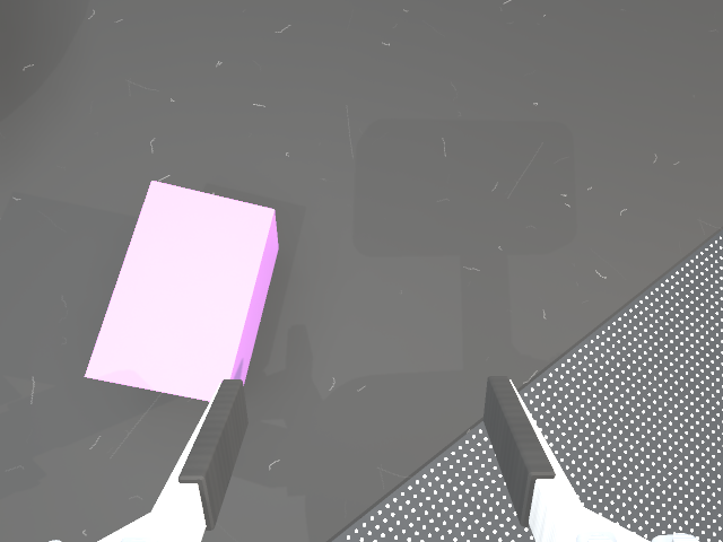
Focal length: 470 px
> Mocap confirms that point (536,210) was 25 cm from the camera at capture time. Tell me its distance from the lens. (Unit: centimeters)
25 cm
